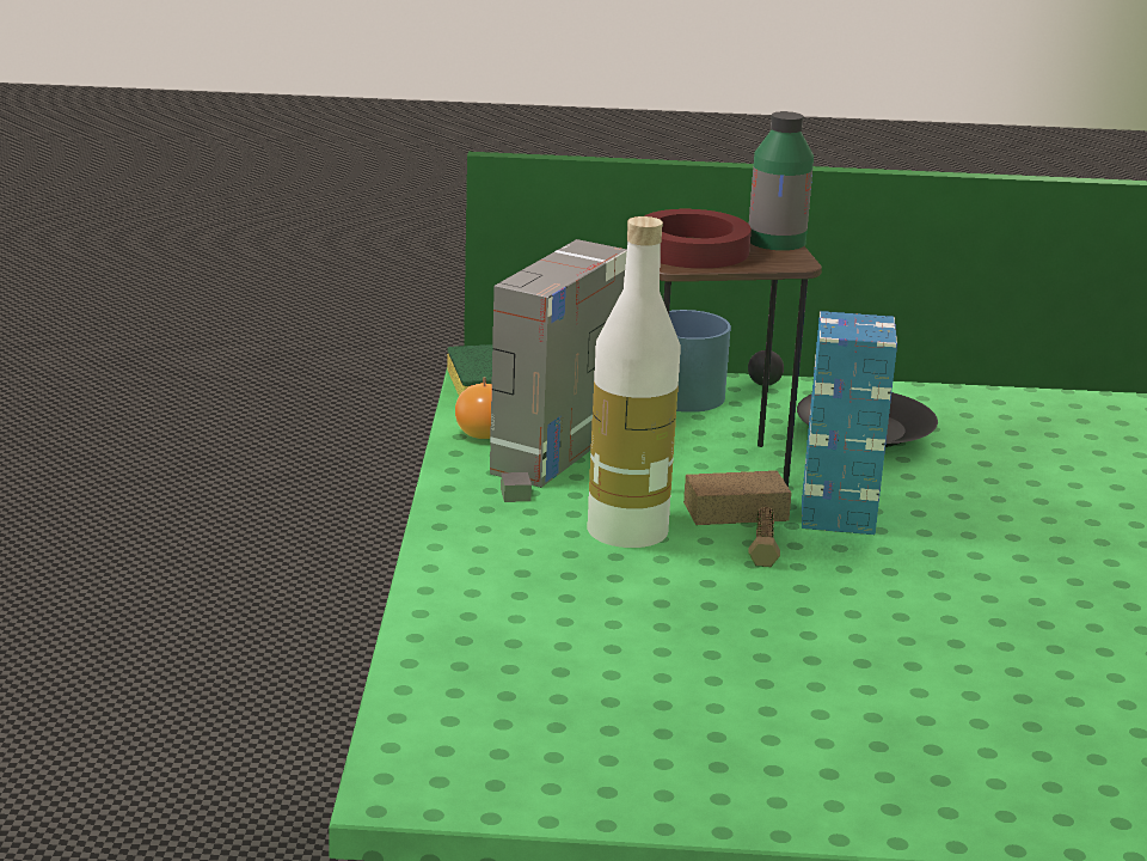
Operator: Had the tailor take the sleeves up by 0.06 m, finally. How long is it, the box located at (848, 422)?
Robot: 0.2 m.
